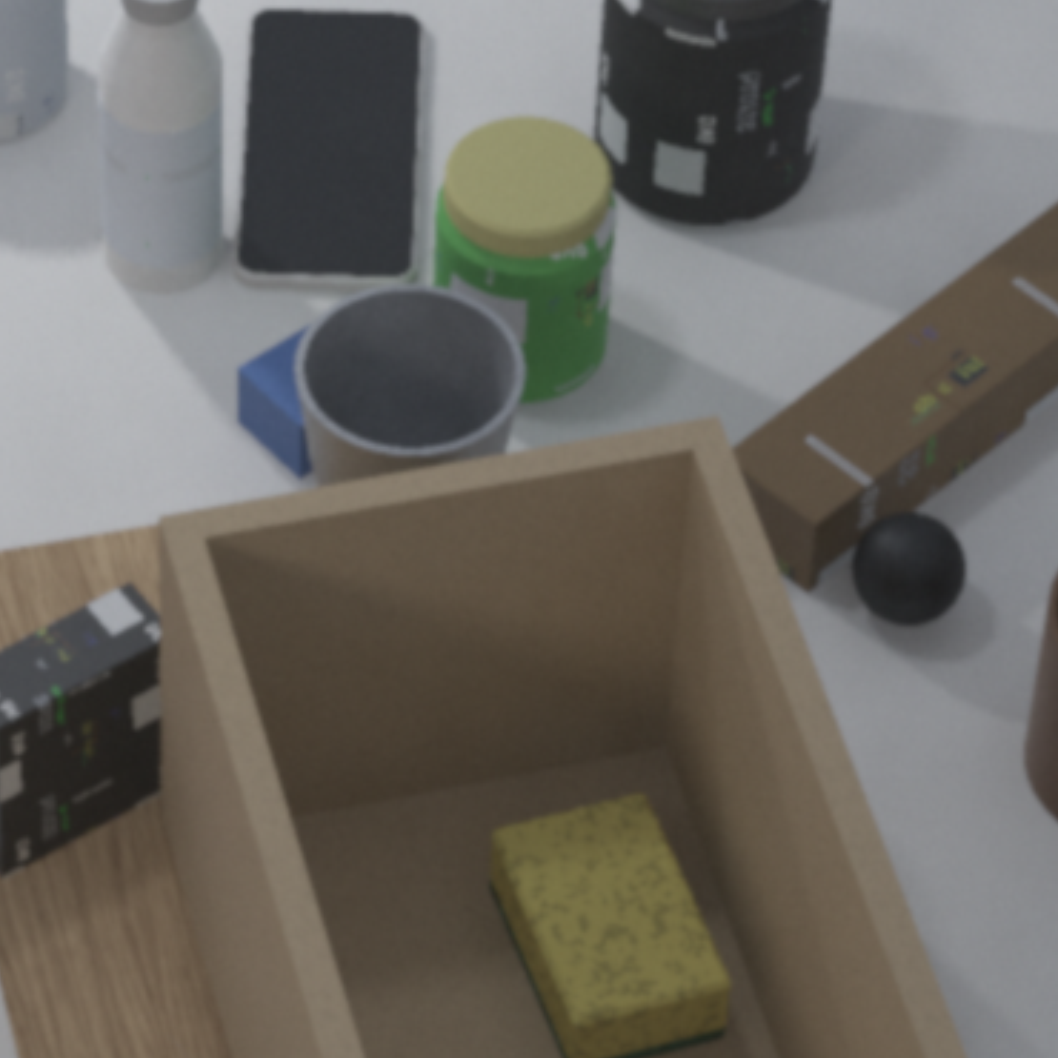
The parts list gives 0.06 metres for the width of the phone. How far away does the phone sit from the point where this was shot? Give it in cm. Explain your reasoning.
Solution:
Physical size ≈ 6.0 cm (given)
Endpoints: (240, 146), (423, 154)
Size in the image = √((423 − 240)² + (154 − 146)²) = 183 px
Focal length ≈ 5950 px
Distance from the camera = focal length × physical size ÷ size in the image = 5950 × 6.0 ÷ 183 = 195.1 cm
